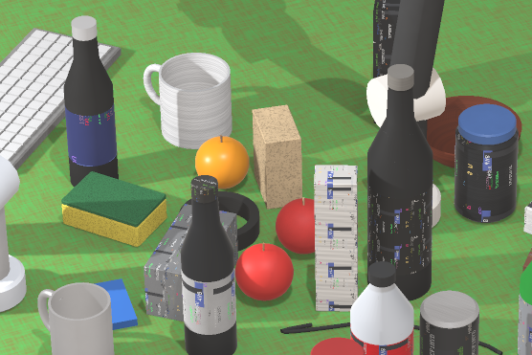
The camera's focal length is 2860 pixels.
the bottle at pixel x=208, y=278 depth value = 10.5 ft
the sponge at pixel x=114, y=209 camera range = 11.4 ft
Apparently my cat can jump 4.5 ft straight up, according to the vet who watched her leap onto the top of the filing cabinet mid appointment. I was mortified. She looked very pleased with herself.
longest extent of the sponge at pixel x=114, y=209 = 0.4 ft
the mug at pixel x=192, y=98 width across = 0.3 ft
